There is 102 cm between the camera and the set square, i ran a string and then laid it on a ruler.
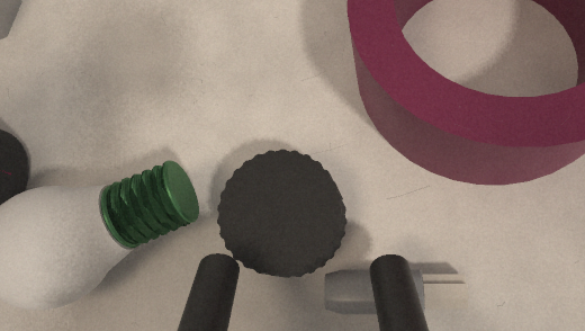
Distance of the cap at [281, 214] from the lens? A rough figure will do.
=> Roughly 16 cm from the viewpoint.
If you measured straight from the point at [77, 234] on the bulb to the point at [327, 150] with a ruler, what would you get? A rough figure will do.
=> approx 10 cm
